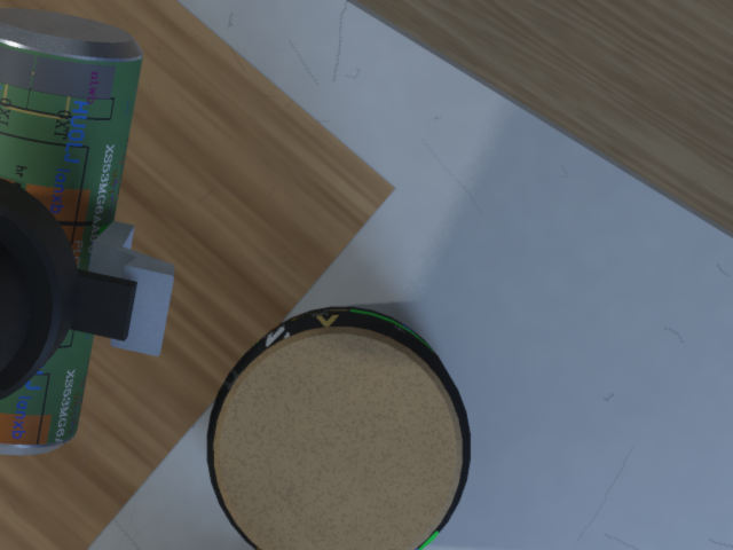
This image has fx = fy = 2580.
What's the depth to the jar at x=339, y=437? The depth is 826 millimeters.
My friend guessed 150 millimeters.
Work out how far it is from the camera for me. The camera is 826 millimeters from the jar at x=339, y=437.
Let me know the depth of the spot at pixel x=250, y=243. Roughly 957 millimeters from the viewpoint.
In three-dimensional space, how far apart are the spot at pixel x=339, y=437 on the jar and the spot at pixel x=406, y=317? 138 millimeters or so.
